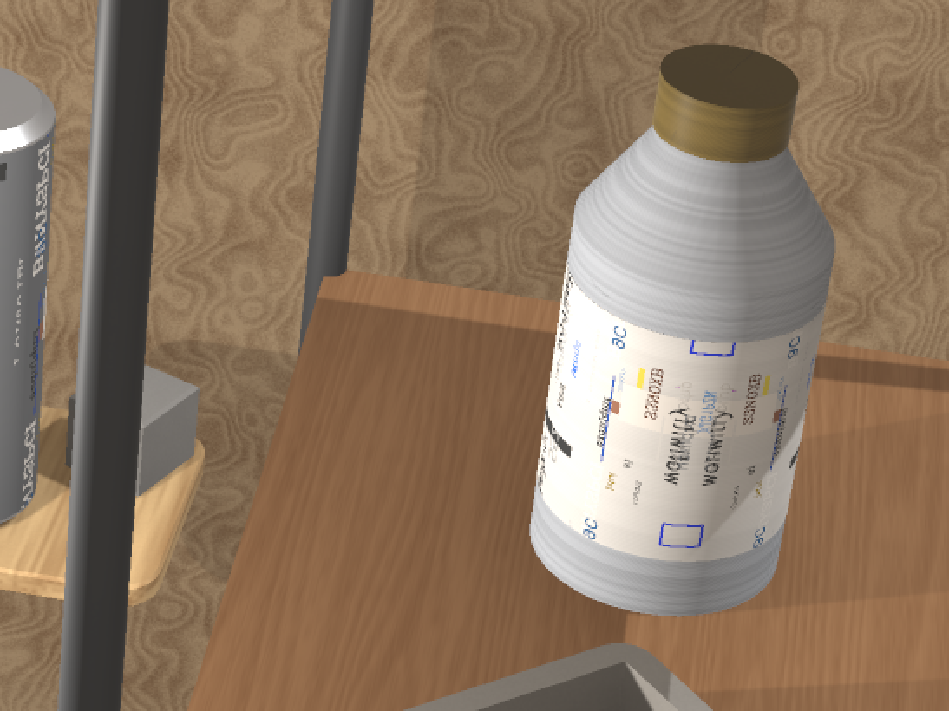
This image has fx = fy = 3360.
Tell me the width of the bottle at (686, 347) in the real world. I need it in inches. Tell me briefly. roughly 2.2 in
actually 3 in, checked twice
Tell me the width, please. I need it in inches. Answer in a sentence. I'll go with the given 3 in.
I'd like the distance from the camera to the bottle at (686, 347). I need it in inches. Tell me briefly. 38 in.
